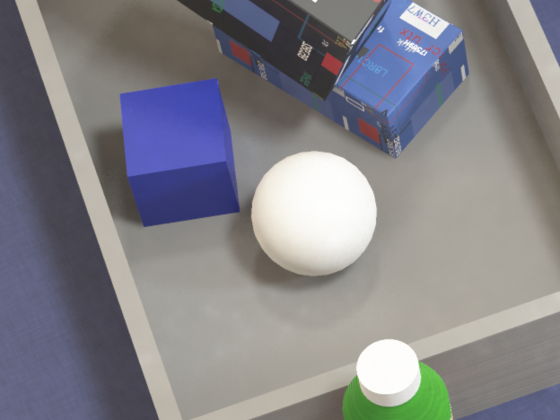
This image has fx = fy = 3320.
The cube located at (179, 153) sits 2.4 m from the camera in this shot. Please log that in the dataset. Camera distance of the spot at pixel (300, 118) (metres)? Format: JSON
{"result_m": 2.49}
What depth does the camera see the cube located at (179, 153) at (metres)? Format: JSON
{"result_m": 2.4}
